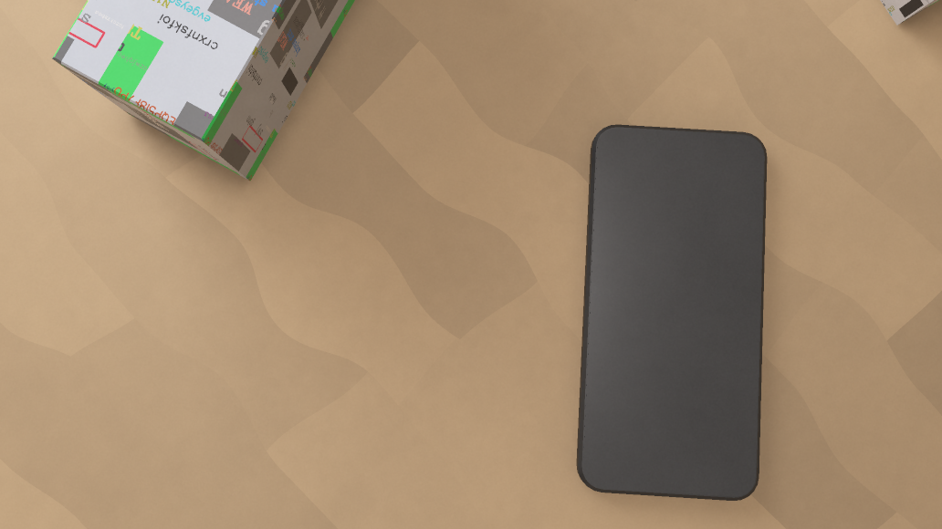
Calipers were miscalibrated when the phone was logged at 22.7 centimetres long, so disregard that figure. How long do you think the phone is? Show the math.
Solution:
Distance ≈ 44.9 cm
Edge pixels: (666, 496), (683, 128)
Span in the image = √((683 - 666)² + (496 - 128)²) = 368 px
Focal length ≈ 1030 px
Real span = distance × span in the image / focal length = 44.9 × 368 / 1030 = 16.0 cm
